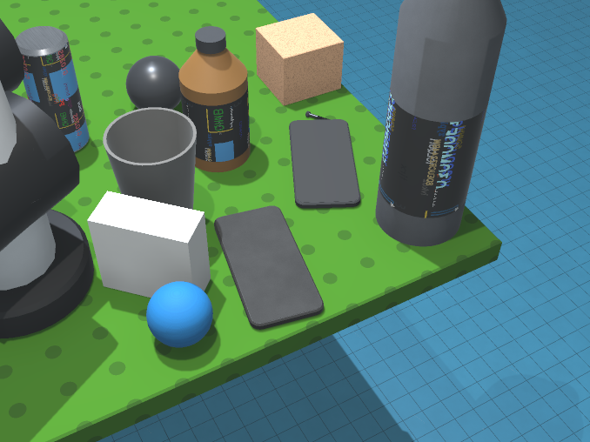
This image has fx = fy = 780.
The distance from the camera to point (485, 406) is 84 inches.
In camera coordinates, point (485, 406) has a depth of 84 inches.
